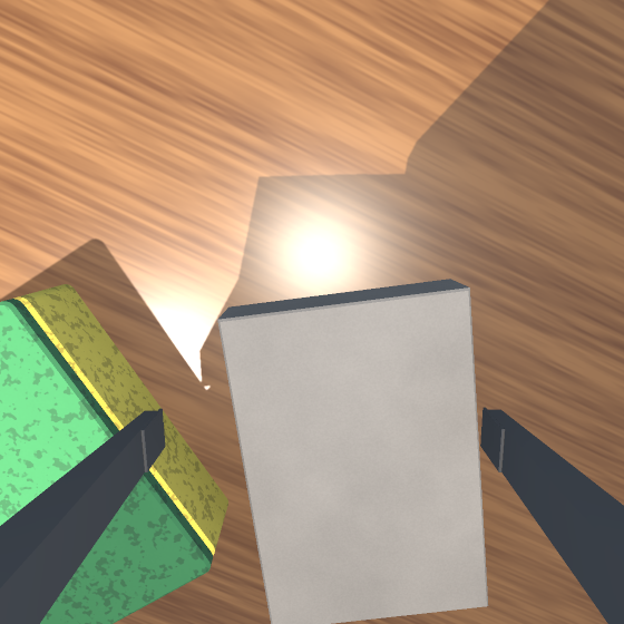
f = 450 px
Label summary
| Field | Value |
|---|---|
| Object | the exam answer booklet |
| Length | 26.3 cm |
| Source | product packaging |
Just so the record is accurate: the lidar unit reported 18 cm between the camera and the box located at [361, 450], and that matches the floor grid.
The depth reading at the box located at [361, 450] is 18 cm.
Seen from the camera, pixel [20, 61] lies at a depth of 17.4 cm.
